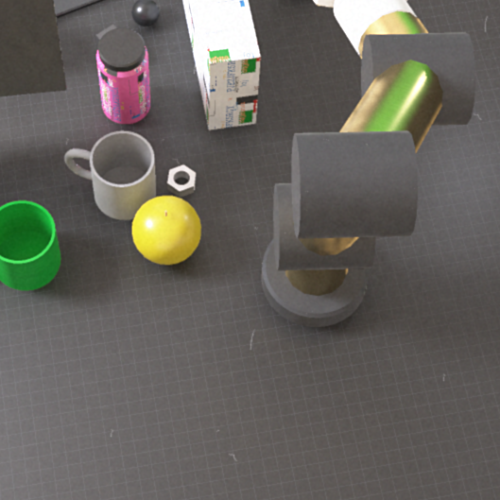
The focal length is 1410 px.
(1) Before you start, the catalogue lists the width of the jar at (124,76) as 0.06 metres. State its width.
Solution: 0.06 metres
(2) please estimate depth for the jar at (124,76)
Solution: 1.71 metres
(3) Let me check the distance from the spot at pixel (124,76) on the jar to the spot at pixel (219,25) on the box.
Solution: 0.13 metres
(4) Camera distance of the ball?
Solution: 1.85 metres
